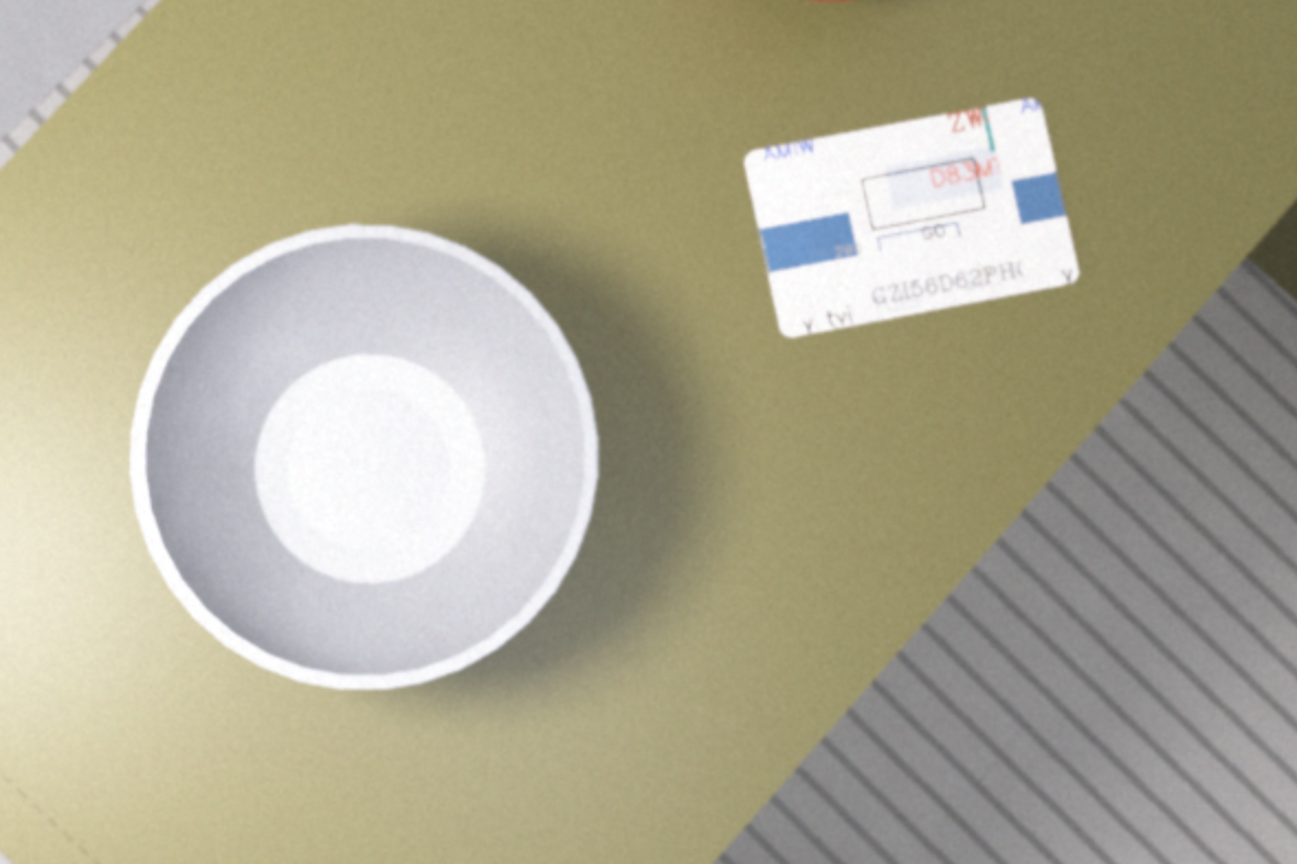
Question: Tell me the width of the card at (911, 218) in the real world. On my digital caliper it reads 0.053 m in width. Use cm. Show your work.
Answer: Physical size ≈ 5.3 cm (given)
There's nothing to calculate: the width is 5.3 cm.
